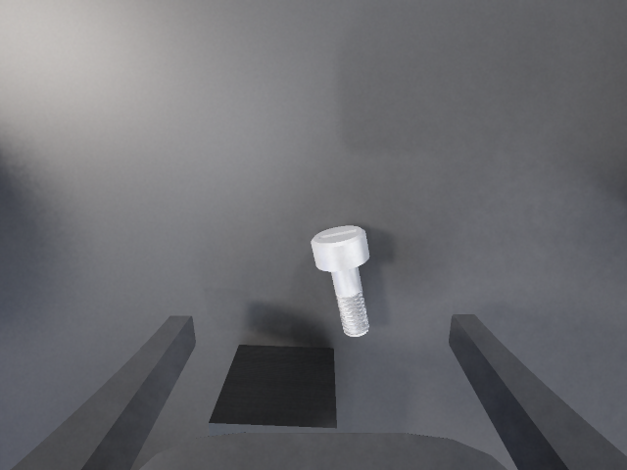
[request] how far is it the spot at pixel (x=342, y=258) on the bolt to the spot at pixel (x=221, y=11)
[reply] roughly 0.086 metres
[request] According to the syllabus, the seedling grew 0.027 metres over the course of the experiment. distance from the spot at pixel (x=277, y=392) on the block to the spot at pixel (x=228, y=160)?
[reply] roughly 0.083 metres
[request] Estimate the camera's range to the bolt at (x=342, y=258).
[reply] roughly 0.11 metres
